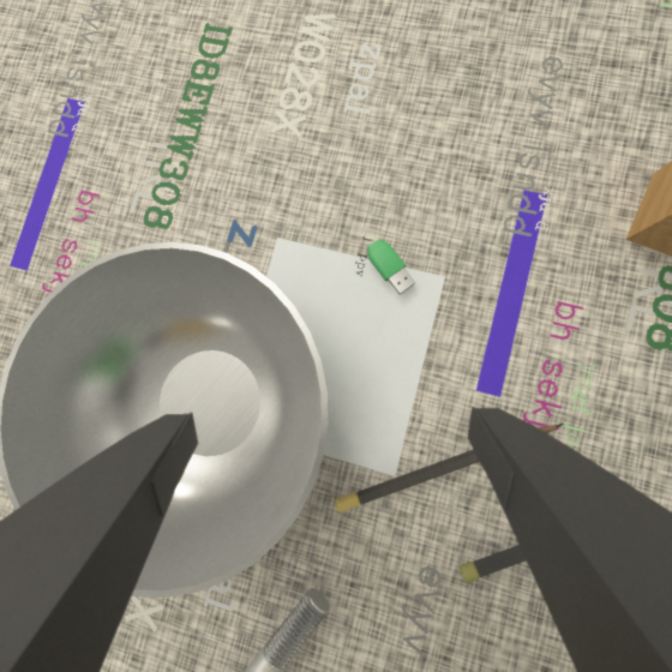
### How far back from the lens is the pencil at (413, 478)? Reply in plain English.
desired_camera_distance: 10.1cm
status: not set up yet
The distance between the lens and the pencil at (413, 478) is 22.2cm.

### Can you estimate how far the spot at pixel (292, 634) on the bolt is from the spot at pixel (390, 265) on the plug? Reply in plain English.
The 3D distance between the spot at pixel (390, 265) on the plug and the spot at pixel (292, 634) on the bolt comes to 21.7cm.

